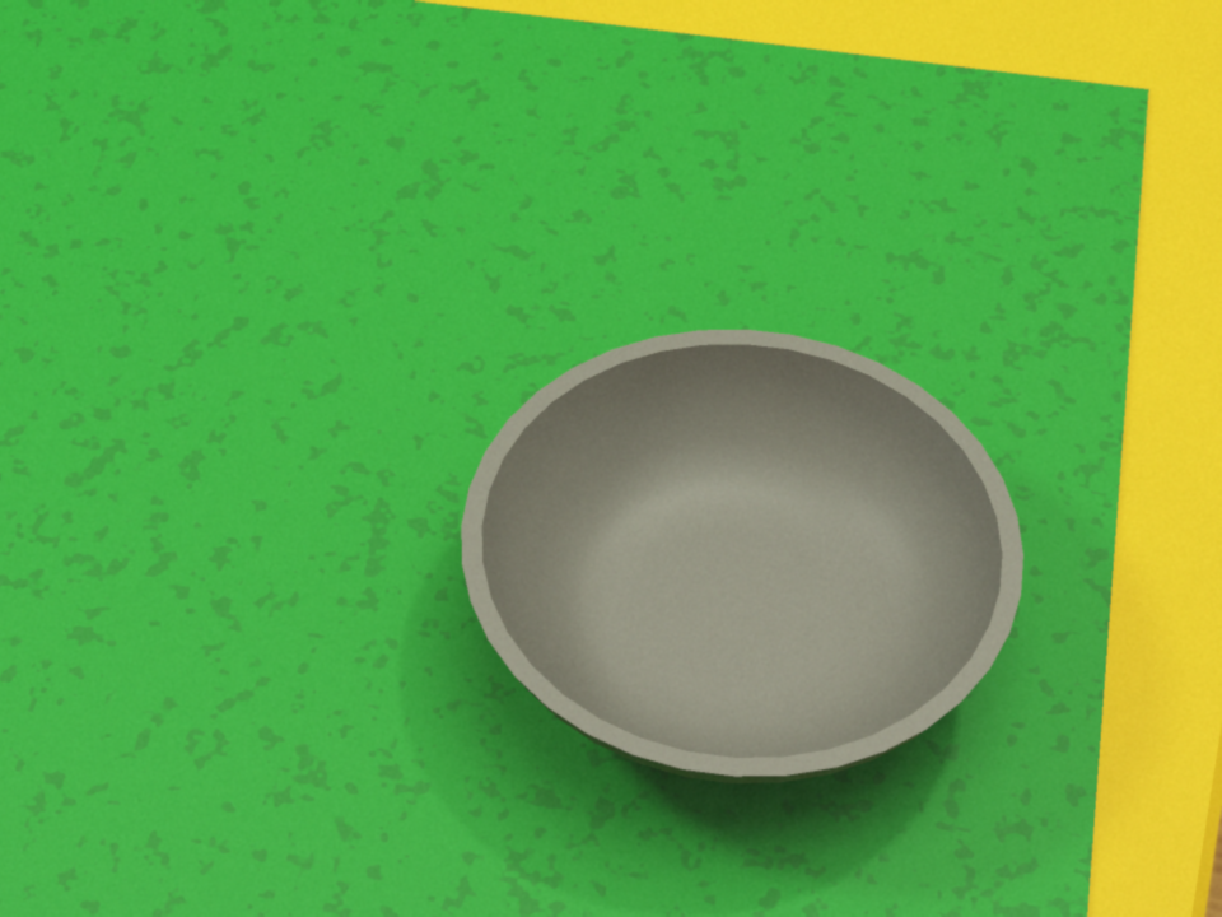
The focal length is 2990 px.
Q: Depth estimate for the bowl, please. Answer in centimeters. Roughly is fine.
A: 46 cm.
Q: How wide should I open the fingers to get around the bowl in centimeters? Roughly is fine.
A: 8 cm.
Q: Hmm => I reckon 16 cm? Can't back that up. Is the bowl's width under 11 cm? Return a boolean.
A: True
